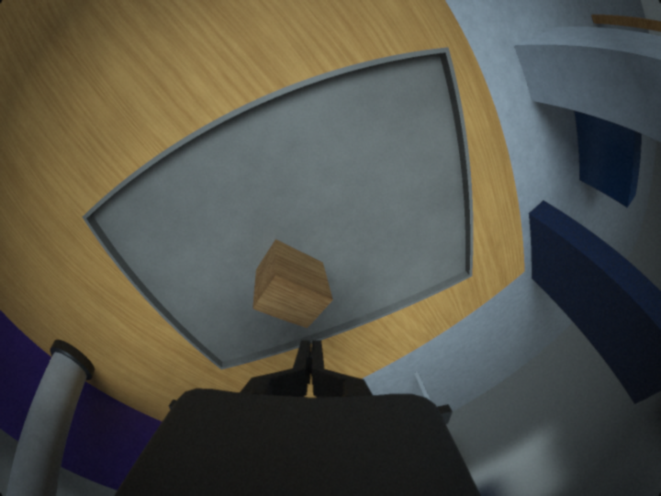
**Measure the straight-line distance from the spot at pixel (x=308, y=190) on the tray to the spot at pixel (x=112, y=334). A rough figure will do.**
12in.

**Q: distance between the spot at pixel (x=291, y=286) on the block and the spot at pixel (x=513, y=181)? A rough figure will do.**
10in.

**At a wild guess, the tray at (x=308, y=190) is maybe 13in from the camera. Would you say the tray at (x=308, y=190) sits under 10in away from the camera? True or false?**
True.

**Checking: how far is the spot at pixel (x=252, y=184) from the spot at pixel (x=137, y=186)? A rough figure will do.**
4in.

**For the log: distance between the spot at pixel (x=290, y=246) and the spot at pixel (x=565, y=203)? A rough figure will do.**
83in.

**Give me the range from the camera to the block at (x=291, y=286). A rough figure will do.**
7in.

